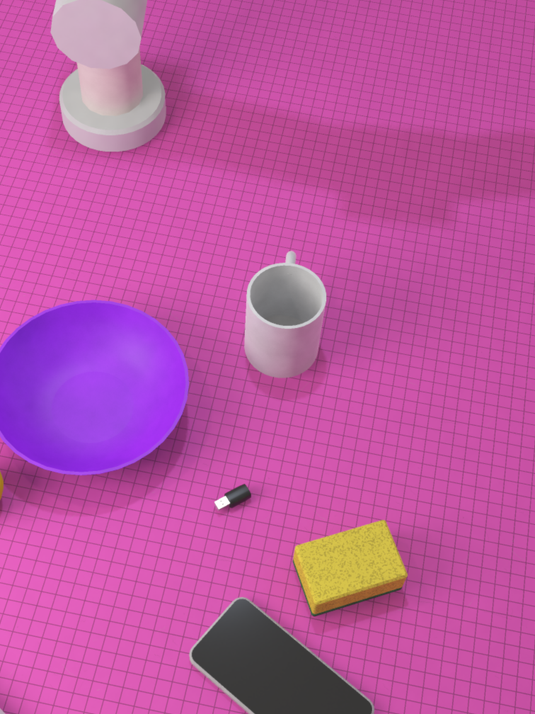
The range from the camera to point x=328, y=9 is 1358 mm.
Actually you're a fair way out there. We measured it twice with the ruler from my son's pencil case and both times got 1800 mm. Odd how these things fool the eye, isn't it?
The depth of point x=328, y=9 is 1800 mm.
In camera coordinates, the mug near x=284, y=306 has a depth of 1450 mm.
